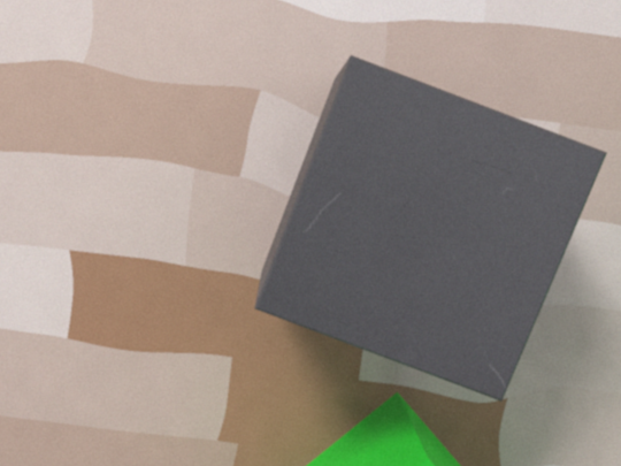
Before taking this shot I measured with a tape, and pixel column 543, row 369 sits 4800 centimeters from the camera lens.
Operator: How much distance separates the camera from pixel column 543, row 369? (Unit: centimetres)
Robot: Roughly 16.7 centimeters. The 4800 centimeters figure must have the wrong number or unit.
